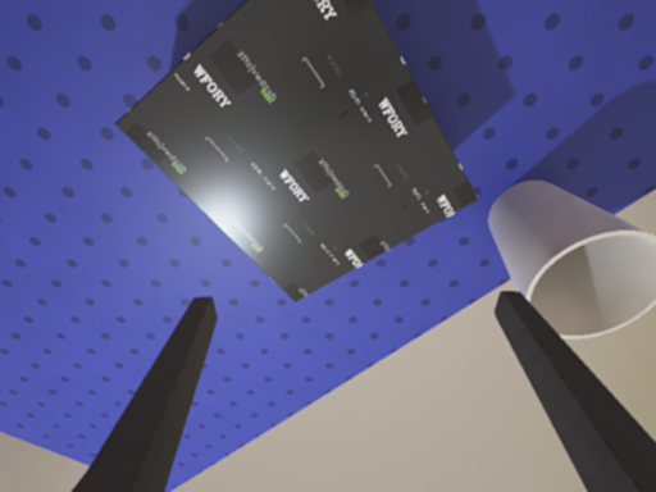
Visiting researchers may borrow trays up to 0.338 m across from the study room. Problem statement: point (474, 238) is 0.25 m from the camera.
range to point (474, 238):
0.25 m
